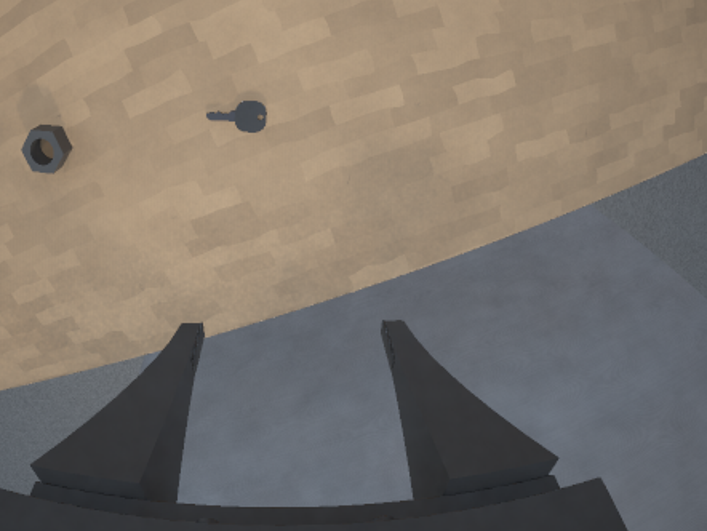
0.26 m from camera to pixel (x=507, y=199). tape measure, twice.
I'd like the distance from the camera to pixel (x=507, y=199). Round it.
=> 0.26 m.
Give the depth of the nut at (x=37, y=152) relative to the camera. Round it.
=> Roughly 0.19 m.
